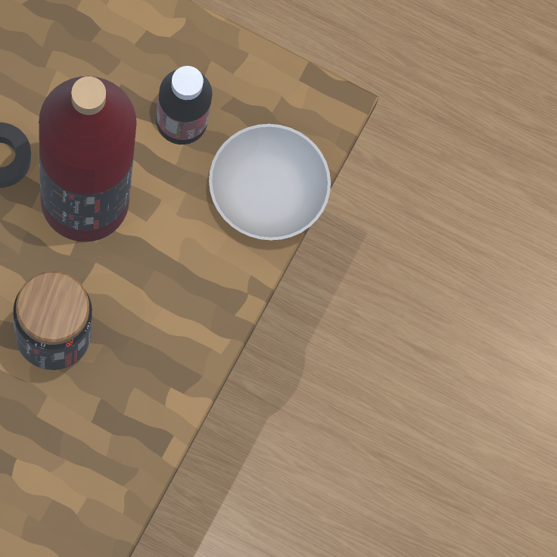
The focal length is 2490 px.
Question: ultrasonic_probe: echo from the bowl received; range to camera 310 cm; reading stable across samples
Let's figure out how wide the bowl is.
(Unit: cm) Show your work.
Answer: Depth ≈ 310.0 cm (given)
Edge pixels: (209, 182), (330, 182)
Size in the image = 330 - 209 = 121 px
Actual size = depth * size in the image / focal length = 310.0 * 121 / 2490 = 15.1 cm
